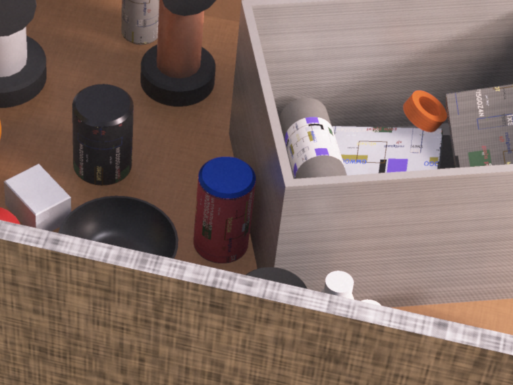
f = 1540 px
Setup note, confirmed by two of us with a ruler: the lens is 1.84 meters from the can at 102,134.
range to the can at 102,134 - 1.84 meters
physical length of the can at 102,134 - 0.13 meters
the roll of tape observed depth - 1.85 meters
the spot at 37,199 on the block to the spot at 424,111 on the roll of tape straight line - 0.48 meters
